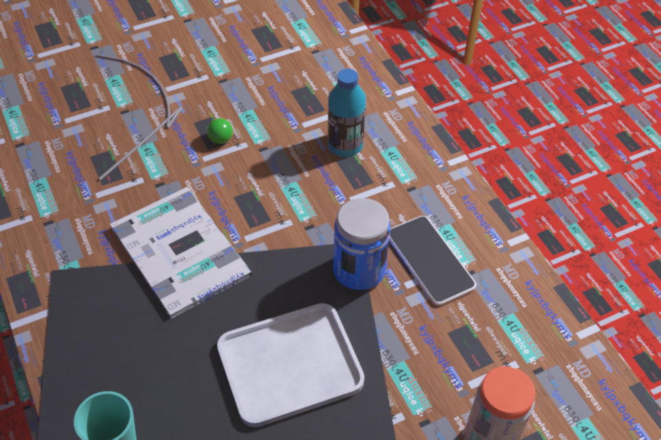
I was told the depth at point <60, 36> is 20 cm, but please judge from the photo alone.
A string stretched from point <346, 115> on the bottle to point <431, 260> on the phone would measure 24.9 cm.
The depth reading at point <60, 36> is 154.3 cm.
